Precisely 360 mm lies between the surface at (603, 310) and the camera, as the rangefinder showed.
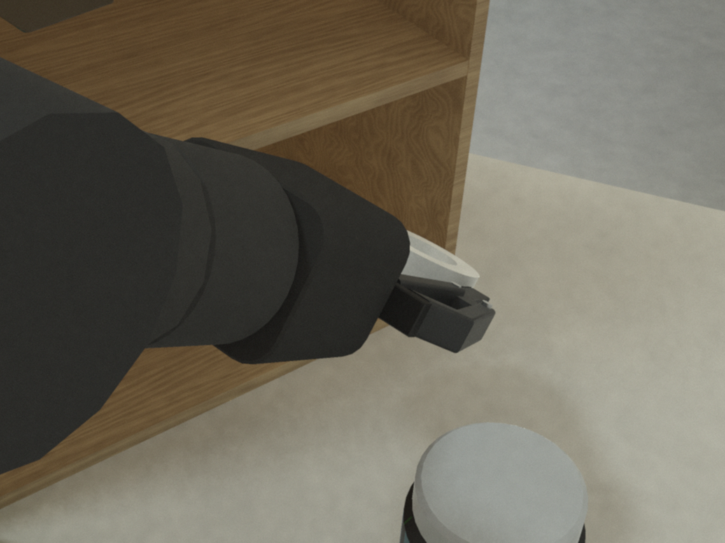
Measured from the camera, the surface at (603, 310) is 360 mm away.
